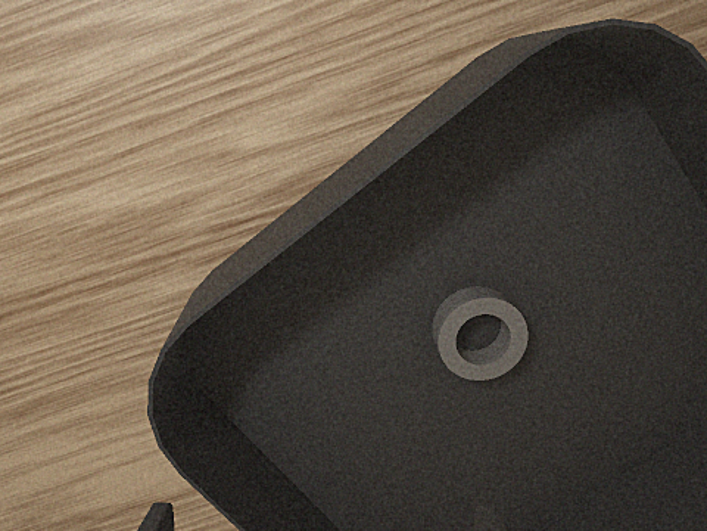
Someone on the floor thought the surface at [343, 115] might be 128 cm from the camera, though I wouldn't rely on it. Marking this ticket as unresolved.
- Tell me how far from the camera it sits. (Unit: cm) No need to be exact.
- 33 cm.
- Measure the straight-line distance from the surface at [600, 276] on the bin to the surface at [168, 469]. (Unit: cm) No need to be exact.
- 30 cm.
